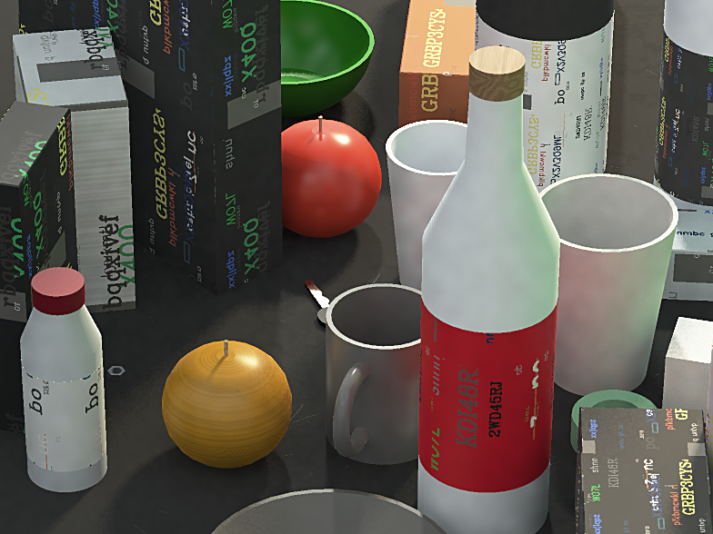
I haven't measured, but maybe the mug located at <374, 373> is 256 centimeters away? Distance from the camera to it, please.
198 centimeters

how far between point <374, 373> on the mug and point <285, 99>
38 centimeters

